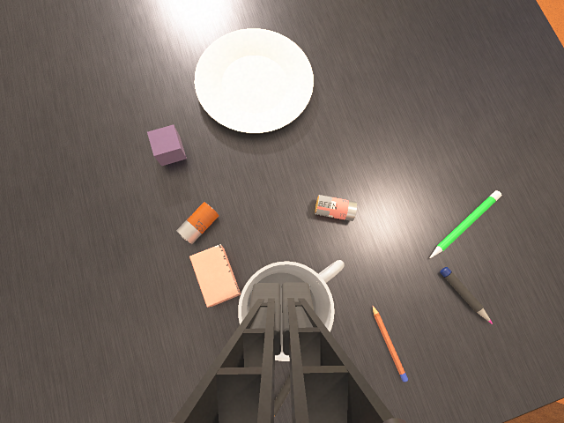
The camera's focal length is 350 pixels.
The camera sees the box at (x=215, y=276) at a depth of 41 centimeters.
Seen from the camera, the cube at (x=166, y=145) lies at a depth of 45 centimeters.
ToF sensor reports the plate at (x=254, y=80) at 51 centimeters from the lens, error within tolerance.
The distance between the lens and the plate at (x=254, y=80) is 51 centimeters.
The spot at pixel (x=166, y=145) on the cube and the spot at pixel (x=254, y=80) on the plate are 16 centimeters apart.
